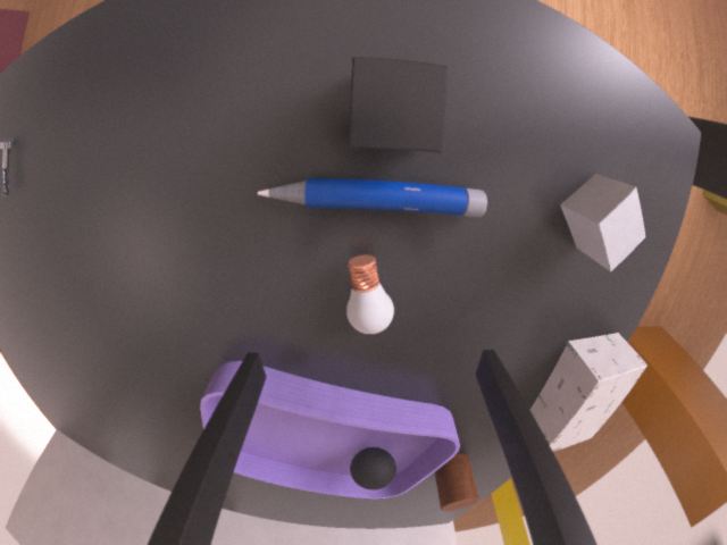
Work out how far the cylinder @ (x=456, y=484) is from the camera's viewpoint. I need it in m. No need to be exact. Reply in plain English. Estimated at 0.22 m.
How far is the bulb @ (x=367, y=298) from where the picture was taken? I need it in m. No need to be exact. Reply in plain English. Somewhere near 0.14 m.
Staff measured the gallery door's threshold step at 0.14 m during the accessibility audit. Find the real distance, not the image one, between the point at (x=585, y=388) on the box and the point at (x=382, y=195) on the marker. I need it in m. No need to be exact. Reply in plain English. ~0.2 m
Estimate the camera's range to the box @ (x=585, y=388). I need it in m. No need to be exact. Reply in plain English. That's 0.15 m.
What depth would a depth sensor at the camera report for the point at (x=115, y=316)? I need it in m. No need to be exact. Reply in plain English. It's about 0.17 m away.
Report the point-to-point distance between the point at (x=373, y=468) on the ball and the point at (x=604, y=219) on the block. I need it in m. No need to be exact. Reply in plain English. Roughly 0.24 m.
